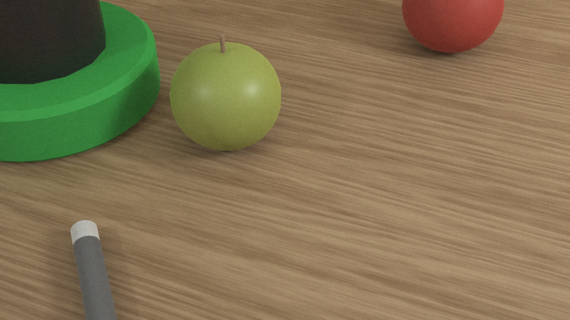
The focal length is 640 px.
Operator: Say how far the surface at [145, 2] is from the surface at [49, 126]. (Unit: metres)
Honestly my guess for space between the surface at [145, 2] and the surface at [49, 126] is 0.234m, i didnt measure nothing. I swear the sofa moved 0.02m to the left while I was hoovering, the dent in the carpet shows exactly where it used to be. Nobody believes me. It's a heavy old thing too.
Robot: 0.192 meters.
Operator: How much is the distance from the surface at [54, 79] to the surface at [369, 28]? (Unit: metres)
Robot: 0.227 meters.
